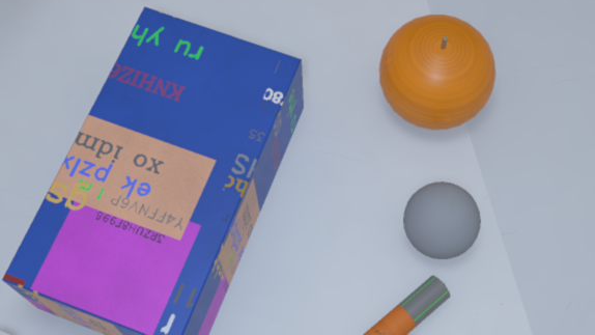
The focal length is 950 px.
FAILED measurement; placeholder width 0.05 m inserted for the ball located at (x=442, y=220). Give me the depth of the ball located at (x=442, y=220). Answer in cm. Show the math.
Actual size ≈ 3.9 cm
Edges: (403, 220), (480, 220)
Apparent size = 480 - 403 = 77 px
Distance from the camera = focal length × actual size / apparent size = 950 × 3.9 / 77 = 48.1 cm
